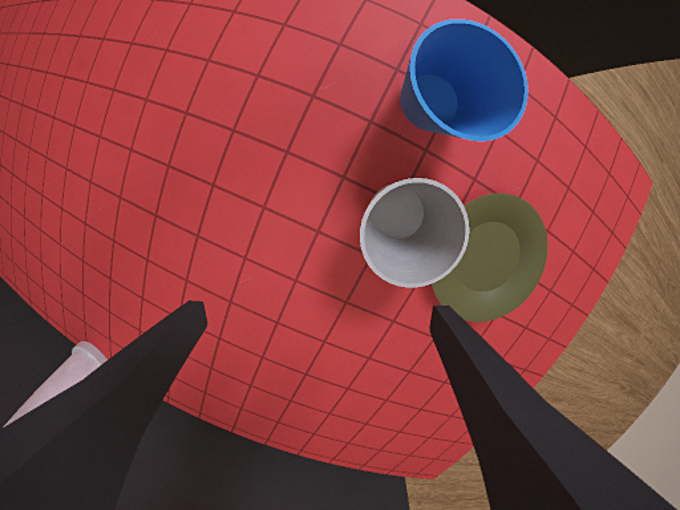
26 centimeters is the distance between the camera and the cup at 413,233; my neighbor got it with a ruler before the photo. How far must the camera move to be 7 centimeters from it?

19 centimeters

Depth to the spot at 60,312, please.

31.1 centimeters

